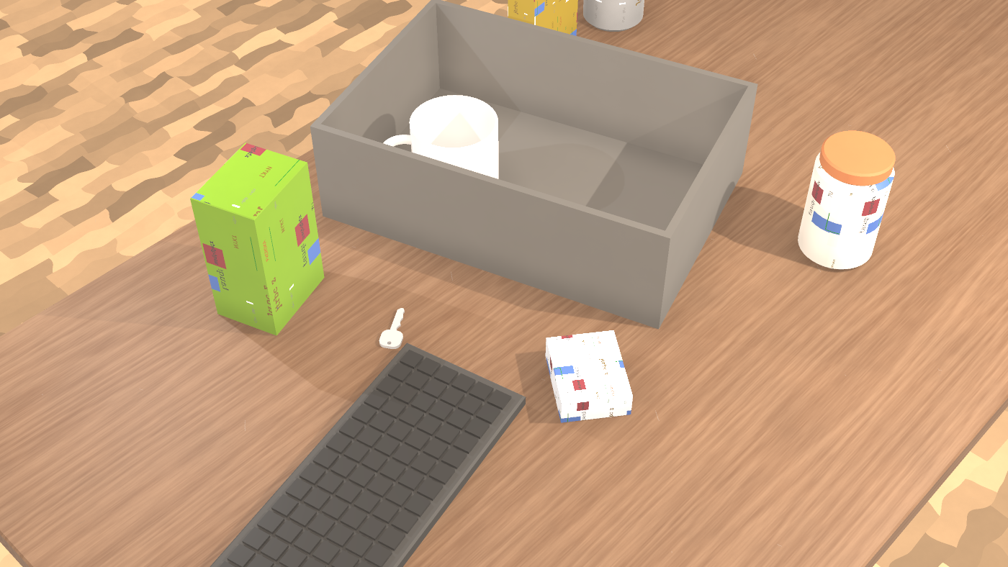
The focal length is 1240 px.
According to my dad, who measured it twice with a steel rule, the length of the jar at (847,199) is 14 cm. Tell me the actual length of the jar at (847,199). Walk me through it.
Actual size ≈ 14.0 cm (given)
There's nothing to calculate: the length is 14.0 cm.
